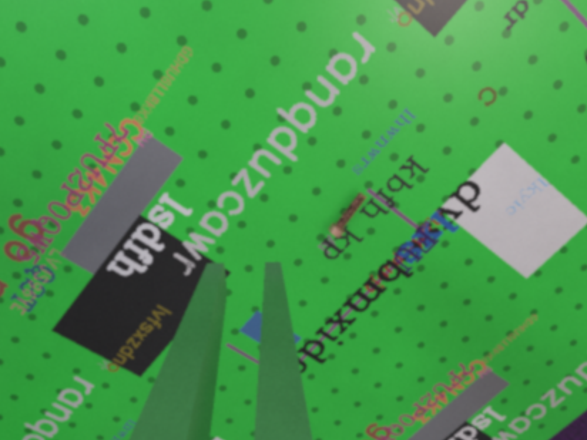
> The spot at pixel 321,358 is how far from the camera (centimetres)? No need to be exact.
30
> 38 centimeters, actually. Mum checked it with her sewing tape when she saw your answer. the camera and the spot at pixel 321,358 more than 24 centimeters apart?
yes
